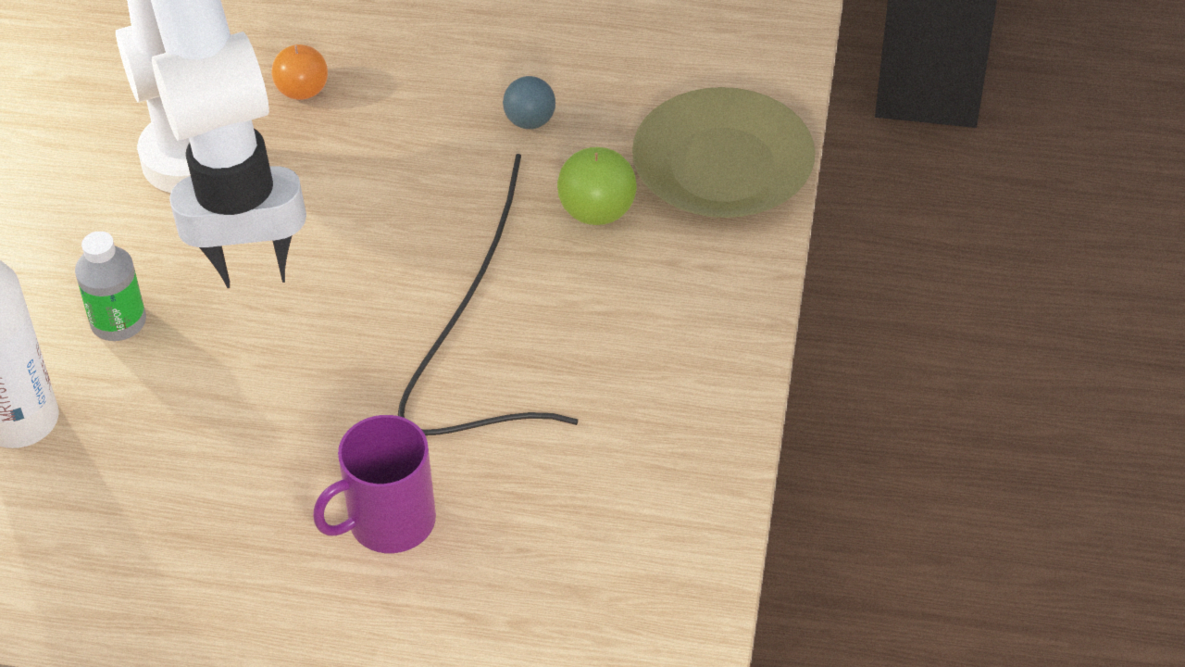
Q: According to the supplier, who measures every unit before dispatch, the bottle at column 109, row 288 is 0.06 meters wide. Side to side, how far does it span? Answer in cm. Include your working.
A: Real size = 6.0 cm (as stated)
No estimate is needed, so the answer is 6.0 cm.
